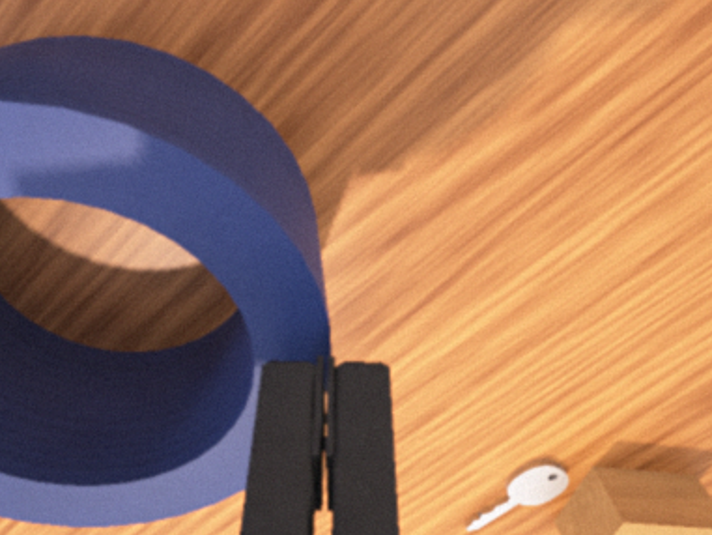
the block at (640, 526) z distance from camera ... 21.6 cm
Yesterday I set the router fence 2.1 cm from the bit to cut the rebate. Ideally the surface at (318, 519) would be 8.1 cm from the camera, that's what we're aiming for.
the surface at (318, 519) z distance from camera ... 23.3 cm
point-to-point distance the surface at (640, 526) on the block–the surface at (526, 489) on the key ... 4 cm
